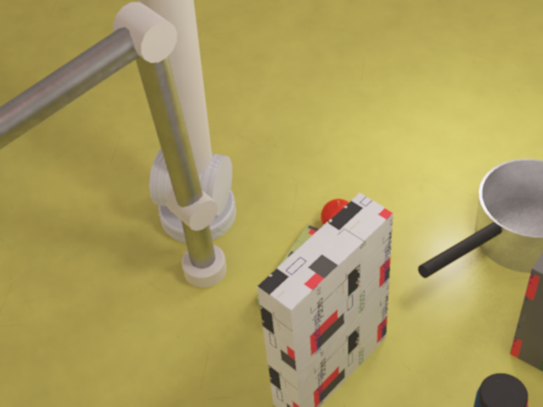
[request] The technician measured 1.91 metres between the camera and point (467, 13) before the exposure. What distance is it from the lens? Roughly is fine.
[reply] 1.91 metres.
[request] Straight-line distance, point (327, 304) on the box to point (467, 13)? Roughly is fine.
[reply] 1.01 metres.
